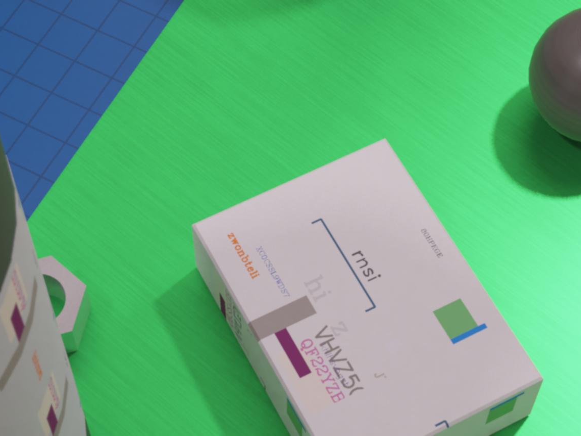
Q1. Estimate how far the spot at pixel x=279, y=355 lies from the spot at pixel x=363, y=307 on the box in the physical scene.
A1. 0.027 m

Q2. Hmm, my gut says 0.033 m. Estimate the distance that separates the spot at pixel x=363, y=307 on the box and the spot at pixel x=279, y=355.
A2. 0.027 m

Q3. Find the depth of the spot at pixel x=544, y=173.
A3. 0.468 m

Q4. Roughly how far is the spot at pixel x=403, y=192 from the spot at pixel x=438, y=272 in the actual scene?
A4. 0.028 m

